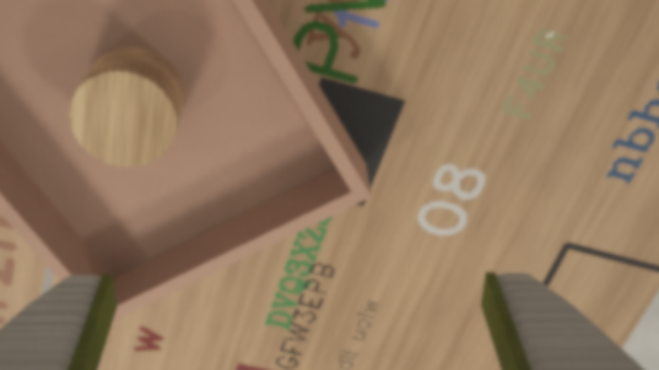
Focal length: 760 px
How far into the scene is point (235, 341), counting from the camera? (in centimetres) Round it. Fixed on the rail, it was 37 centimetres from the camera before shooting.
37 centimetres
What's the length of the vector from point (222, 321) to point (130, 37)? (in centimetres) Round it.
15 centimetres
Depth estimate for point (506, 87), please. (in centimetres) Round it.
31 centimetres
